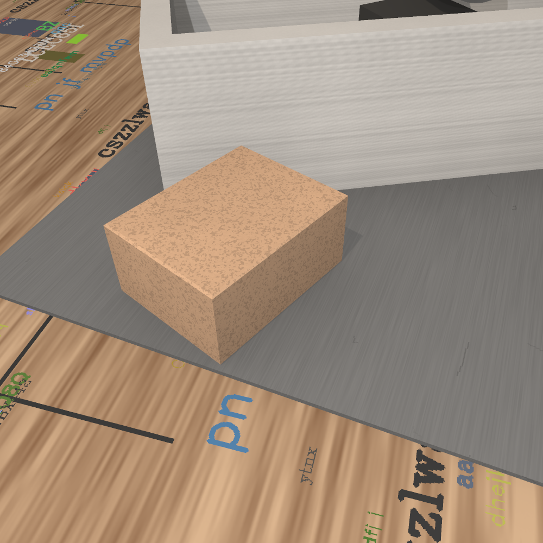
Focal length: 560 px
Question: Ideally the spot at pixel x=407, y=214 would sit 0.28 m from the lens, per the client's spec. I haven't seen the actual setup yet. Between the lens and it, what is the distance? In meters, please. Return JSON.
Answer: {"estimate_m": 0.257}

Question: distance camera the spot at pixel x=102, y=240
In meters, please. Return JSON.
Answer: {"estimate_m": 0.247}

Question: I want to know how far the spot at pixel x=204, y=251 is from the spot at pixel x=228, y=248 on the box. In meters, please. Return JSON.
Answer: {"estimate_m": 0.008}

